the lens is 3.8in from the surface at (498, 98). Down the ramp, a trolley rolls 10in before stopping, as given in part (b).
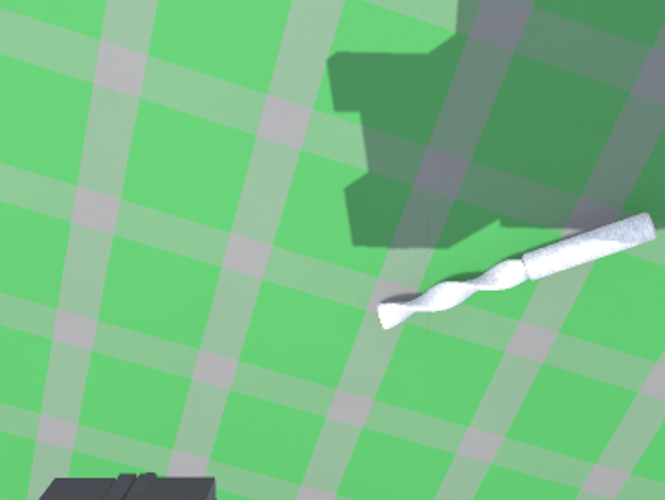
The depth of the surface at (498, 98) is 3.8in.
